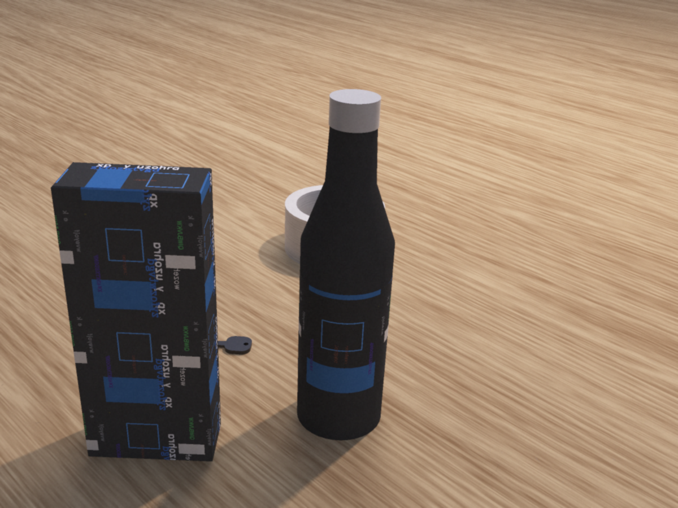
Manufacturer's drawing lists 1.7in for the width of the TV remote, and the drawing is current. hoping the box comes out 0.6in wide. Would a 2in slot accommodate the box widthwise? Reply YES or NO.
NO.

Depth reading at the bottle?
18.7in.

